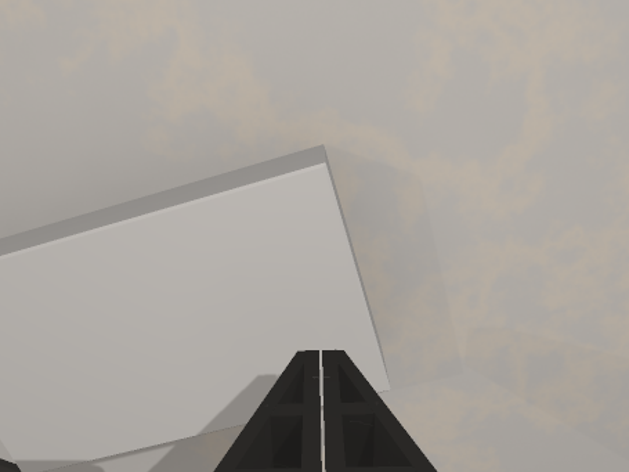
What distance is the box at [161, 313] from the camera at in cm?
13.7
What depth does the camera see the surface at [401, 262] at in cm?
15.9
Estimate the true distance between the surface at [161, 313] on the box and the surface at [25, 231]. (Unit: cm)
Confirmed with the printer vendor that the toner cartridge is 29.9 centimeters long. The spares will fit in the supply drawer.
5.4
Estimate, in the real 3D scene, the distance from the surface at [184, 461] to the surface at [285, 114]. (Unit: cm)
13.3
